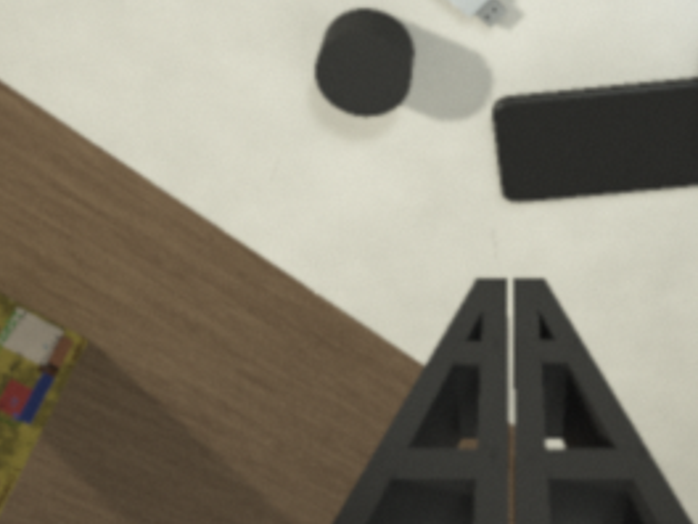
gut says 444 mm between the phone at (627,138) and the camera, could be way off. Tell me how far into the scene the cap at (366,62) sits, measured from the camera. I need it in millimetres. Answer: 359
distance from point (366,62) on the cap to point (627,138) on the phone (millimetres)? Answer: 151
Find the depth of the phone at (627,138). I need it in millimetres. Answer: 389
